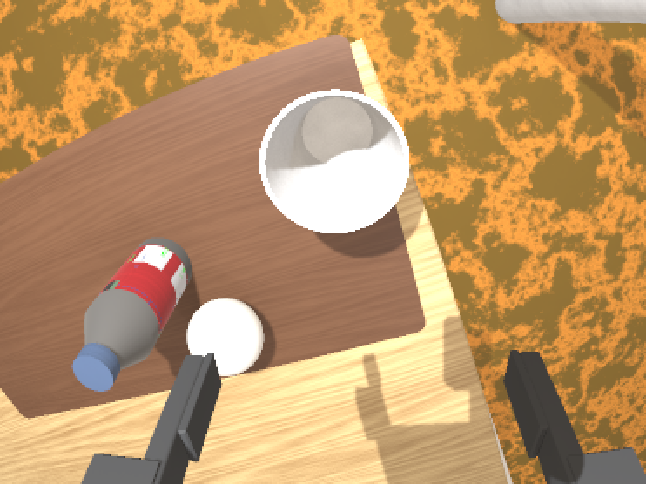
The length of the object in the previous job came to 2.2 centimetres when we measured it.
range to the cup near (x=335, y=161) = 35 centimetres
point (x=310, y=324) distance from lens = 41.8 centimetres
